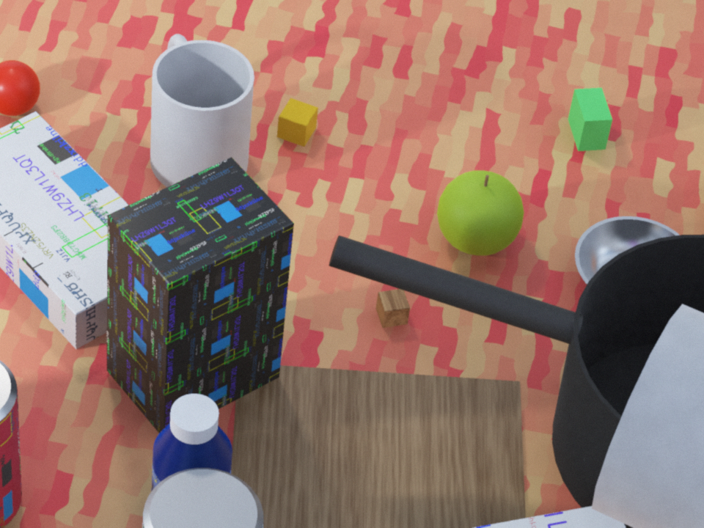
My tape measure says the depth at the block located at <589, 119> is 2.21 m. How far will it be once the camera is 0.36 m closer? It works out to 1.85 m.
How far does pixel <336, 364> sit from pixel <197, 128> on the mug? I get 0.25 m.
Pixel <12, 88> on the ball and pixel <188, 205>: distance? It comes to 0.37 m.
